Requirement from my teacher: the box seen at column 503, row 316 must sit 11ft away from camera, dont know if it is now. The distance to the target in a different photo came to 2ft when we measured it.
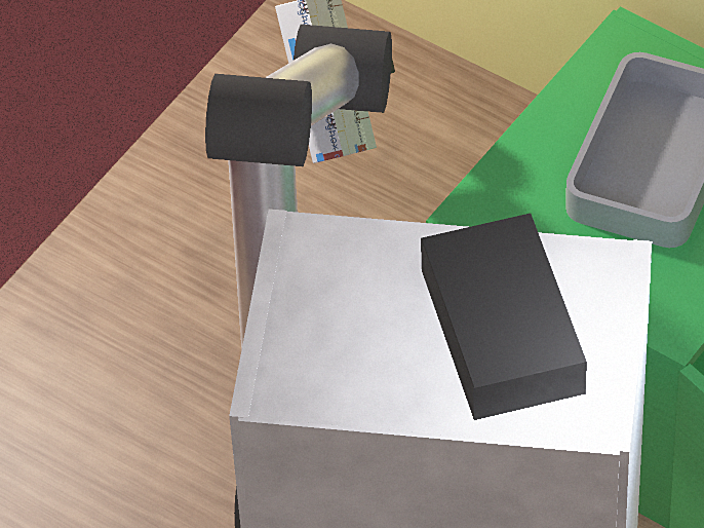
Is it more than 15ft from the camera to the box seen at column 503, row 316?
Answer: no
